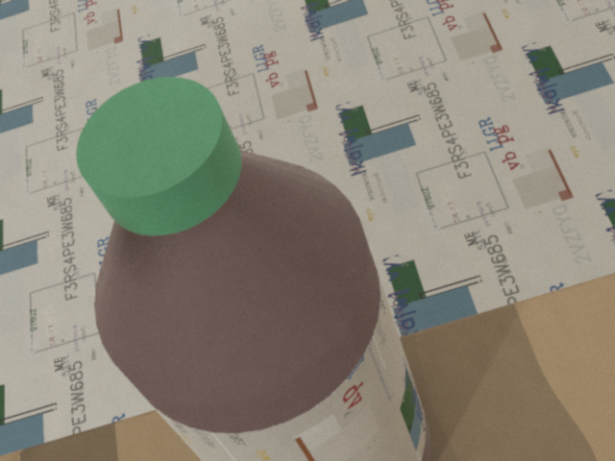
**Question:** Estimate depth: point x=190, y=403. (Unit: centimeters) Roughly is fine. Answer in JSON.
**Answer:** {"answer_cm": 21}

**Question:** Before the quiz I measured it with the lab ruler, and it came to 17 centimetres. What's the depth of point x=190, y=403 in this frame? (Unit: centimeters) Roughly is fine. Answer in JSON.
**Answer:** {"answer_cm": 17}

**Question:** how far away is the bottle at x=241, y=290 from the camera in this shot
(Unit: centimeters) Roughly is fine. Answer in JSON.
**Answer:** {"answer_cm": 16}

